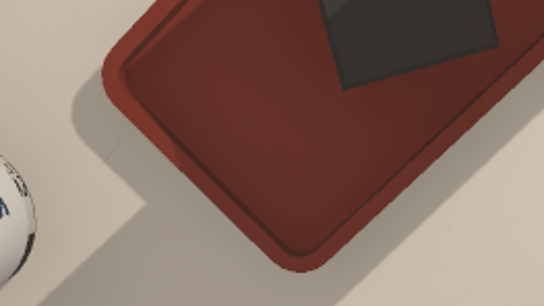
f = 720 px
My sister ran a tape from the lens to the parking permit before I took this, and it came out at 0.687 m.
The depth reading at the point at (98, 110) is 0.24 m.
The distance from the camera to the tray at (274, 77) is 0.228 m.
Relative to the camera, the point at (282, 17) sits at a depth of 0.226 m.
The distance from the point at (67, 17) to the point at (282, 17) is 0.067 m.
